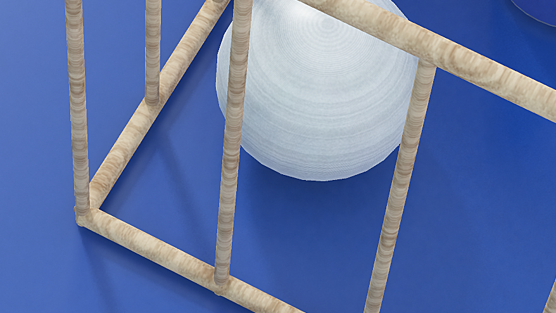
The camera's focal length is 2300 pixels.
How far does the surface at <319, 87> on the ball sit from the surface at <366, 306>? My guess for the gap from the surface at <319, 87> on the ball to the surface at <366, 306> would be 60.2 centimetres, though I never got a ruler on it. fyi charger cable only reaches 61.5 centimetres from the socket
6.9 centimetres
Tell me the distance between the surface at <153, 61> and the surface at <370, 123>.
7.4 centimetres
